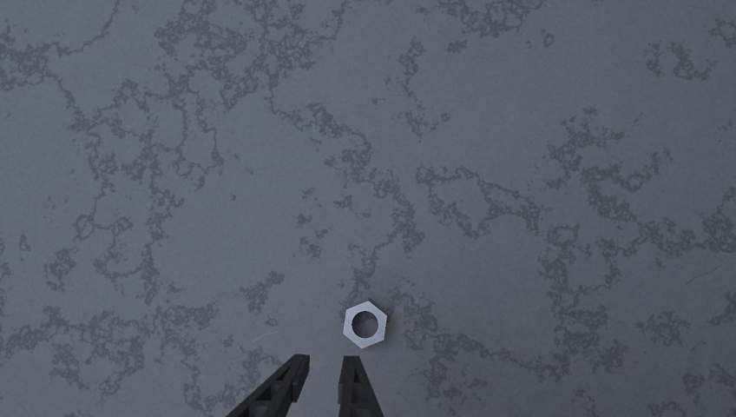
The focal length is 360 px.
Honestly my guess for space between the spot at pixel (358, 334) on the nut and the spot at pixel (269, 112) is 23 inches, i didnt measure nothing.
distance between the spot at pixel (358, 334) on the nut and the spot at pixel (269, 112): 6.3 inches
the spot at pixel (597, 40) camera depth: 9.6 inches
